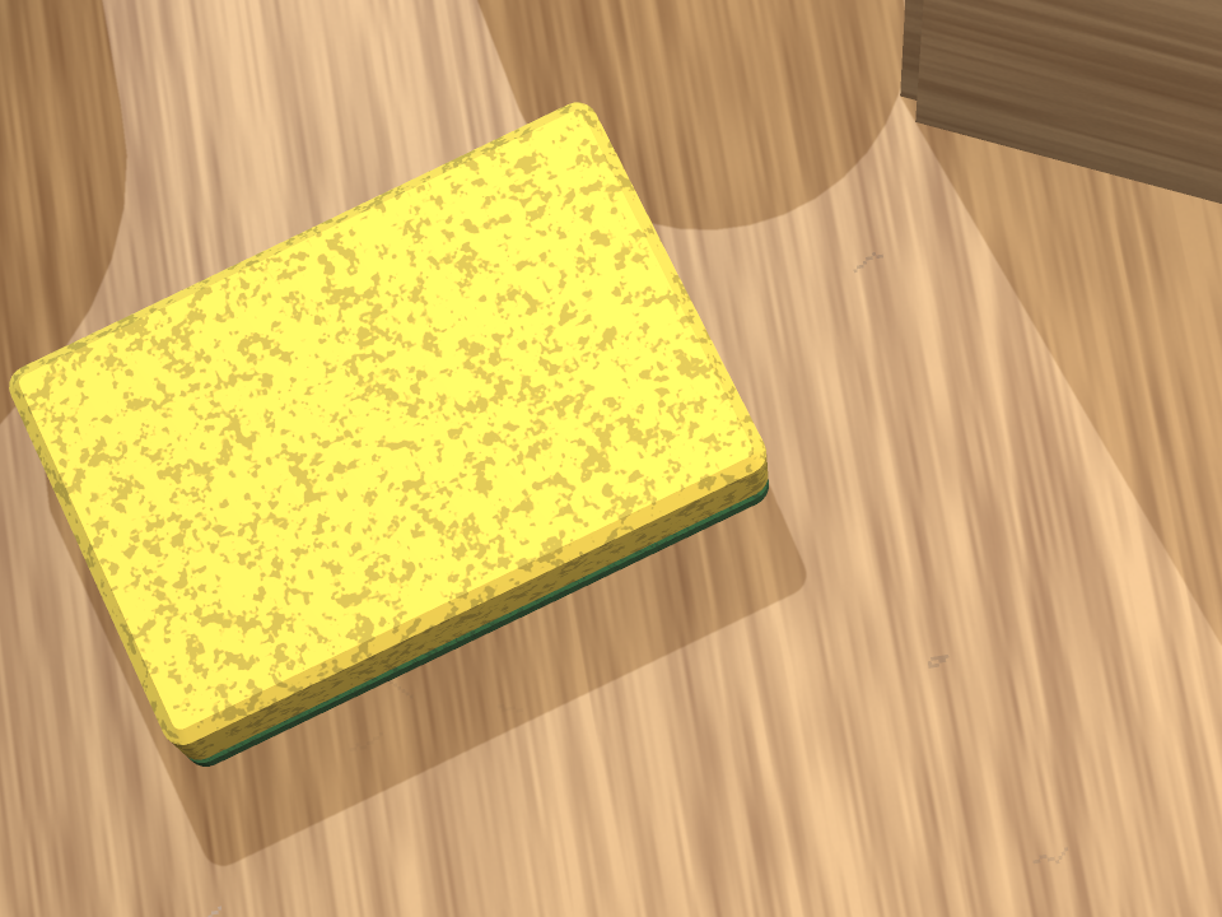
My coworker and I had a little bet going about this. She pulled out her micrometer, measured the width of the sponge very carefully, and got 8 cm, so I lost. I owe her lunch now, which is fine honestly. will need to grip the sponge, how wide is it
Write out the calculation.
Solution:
True size ≈ 8.0 cm (given)
No estimate is needed, so the answer is 8.0 cm.
